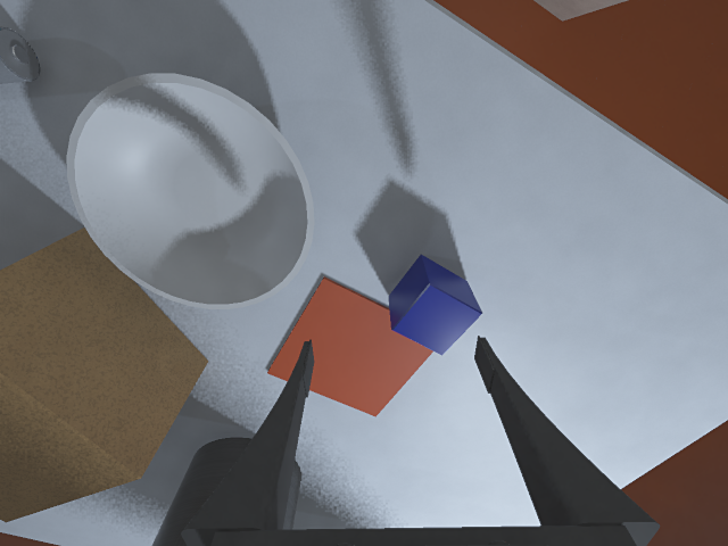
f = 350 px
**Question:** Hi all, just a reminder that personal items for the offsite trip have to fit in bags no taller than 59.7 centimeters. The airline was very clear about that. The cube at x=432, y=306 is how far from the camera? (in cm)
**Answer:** around 16.6 cm

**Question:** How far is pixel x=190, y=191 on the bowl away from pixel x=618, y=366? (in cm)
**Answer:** around 27.6 cm

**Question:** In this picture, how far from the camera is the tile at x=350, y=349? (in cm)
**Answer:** around 21.8 cm

